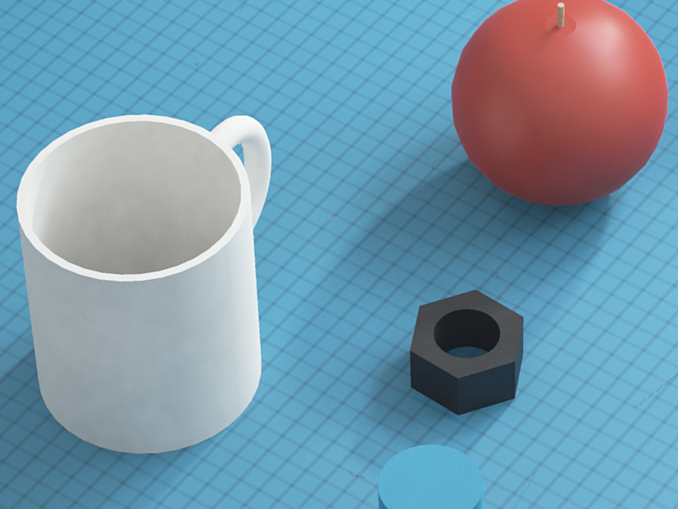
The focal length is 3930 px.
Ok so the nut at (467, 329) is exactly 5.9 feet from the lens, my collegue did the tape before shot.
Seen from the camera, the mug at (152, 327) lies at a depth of 5.6 feet.
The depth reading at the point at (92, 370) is 5.7 feet.
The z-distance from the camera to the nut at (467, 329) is 5.9 feet.
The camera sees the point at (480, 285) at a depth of 6 feet.
